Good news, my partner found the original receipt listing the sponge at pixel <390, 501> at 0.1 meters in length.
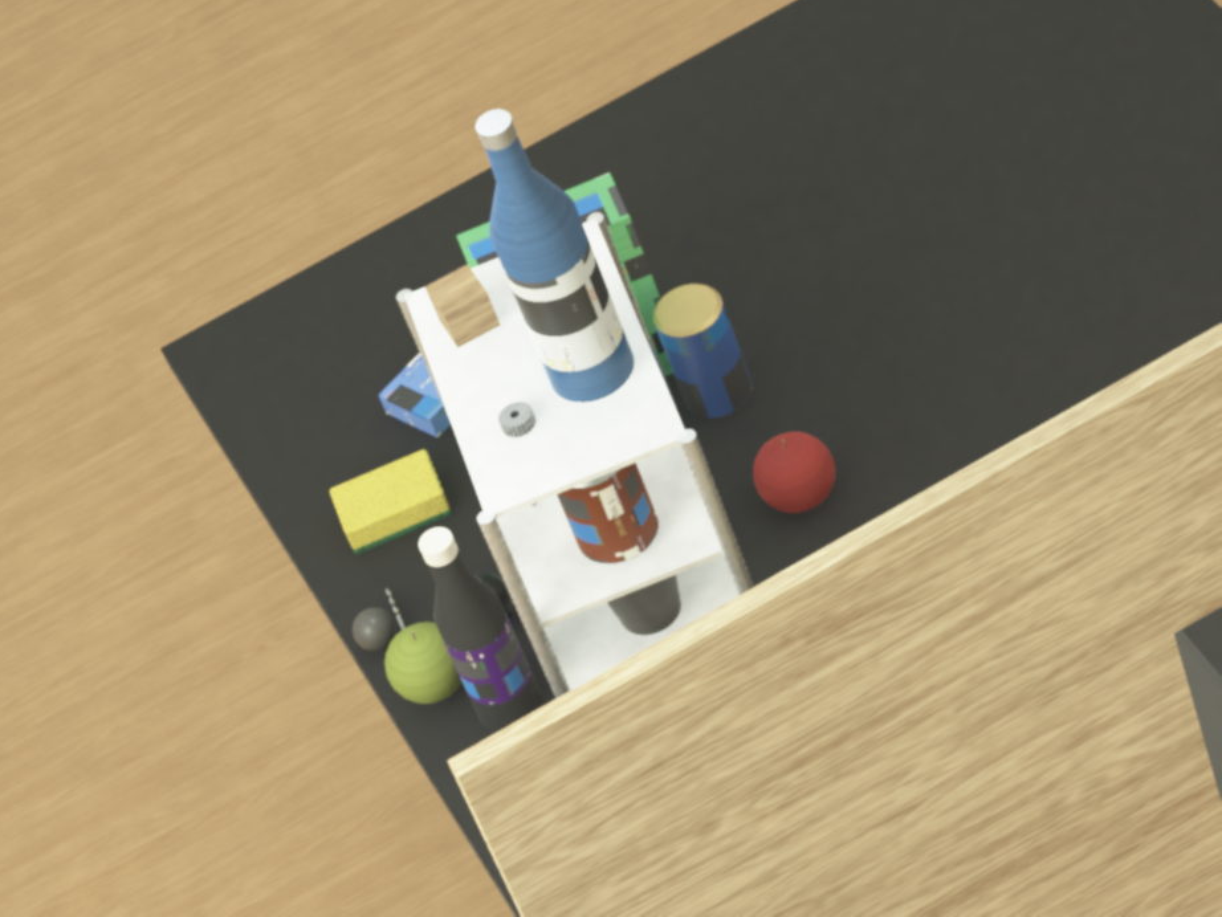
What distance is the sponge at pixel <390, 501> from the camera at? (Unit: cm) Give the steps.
Actual size ≈ 10.0 cm (given)
Opposite edges: (342, 522), (438, 481)
Size in the image = √((438 - 342)² + (522 - 481)²) = 104 px
Focal length ≈ 4500 px
Distance from the camera = focal length · actual size / size in the image = 4500 · 10.0 / 104 = 432.7 cm
